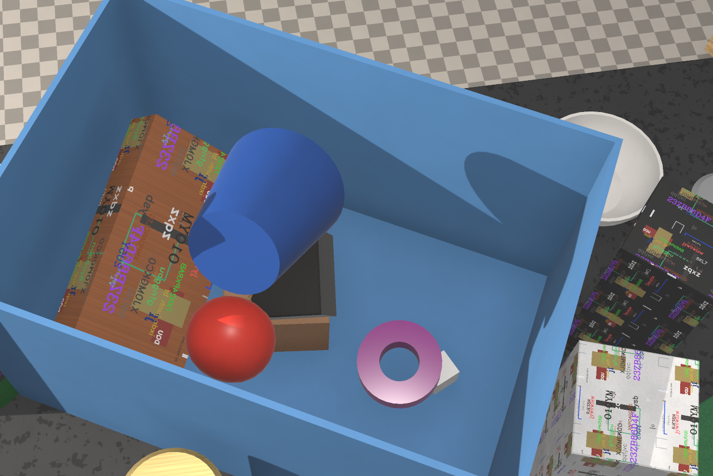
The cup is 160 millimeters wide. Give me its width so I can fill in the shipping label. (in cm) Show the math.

True span = 16.0 cm (given)
No estimate is needed, so the answer is 16.0 cm.
